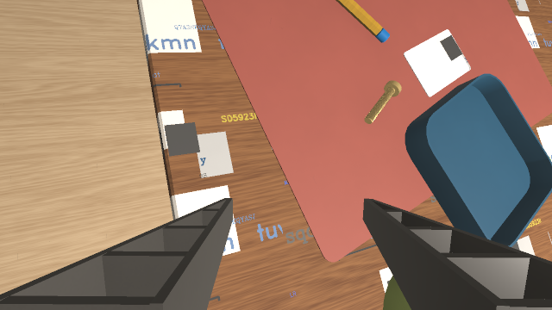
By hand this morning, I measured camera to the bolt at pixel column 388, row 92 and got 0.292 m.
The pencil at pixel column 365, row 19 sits 0.304 m from the camera.
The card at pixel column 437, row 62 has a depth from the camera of 0.341 m.
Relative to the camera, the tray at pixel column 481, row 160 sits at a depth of 0.331 m.
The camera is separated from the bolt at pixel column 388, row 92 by 0.292 m.
